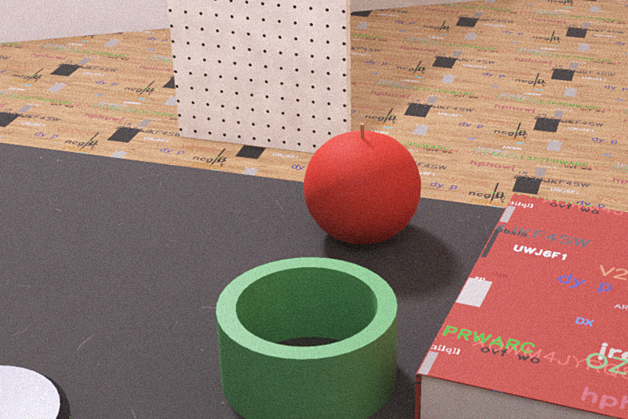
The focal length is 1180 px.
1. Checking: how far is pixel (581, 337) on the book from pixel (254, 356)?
Just about 6.9 inches.
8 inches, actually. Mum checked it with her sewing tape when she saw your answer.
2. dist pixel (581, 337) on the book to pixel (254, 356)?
8 inches
